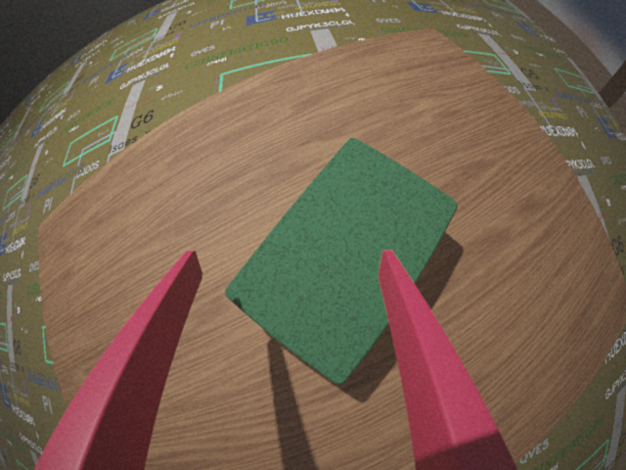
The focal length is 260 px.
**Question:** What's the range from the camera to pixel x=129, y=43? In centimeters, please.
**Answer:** Roughly 28.4 centimetres

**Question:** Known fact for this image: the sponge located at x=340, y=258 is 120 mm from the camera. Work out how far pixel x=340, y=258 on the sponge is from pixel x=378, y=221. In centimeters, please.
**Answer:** Roughly 2.5 centimetres

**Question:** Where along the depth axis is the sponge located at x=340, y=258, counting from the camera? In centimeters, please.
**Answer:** 12 centimetres

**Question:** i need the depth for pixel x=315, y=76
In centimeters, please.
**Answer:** Roughly 20.5 centimetres

